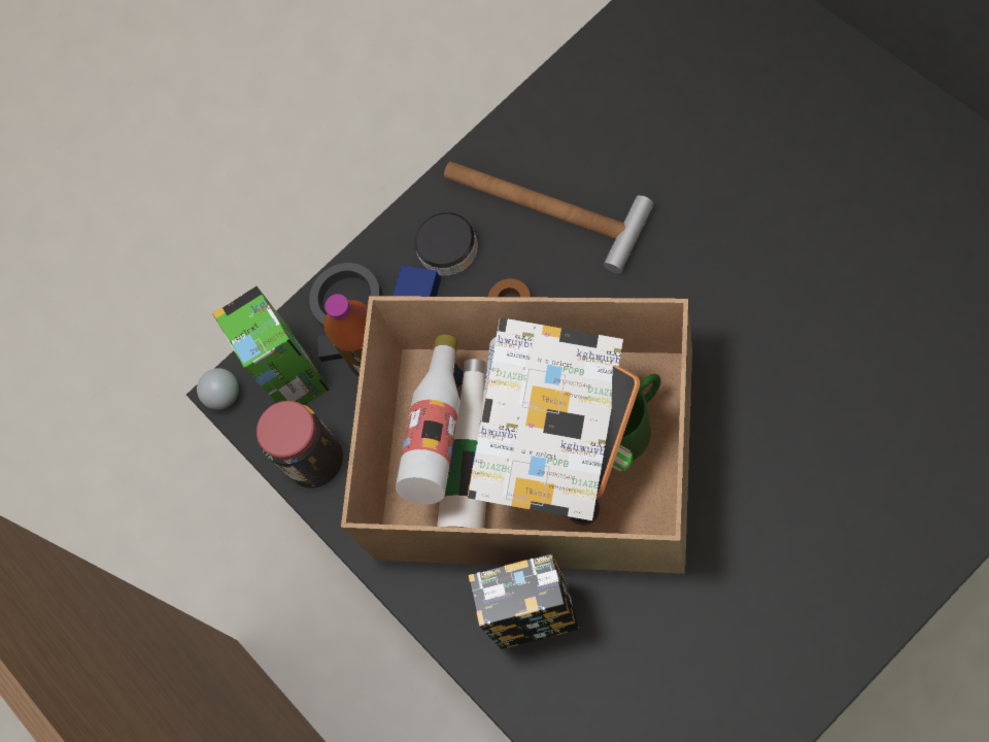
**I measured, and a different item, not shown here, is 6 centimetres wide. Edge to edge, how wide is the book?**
15 centimetres

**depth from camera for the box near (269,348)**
171 centimetres

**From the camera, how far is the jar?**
171 centimetres

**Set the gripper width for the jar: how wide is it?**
8 centimetres

